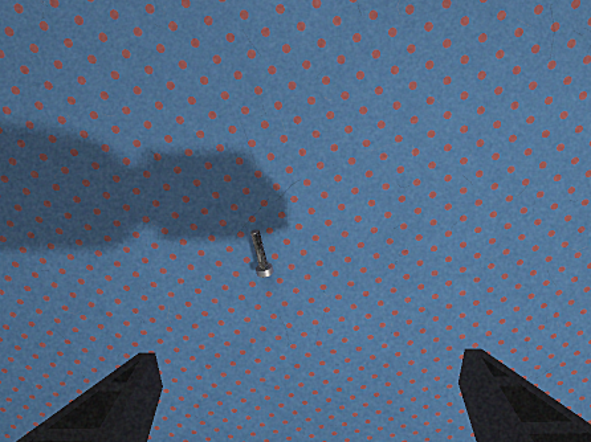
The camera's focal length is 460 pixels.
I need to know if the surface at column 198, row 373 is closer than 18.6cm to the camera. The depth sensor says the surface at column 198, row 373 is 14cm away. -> yes
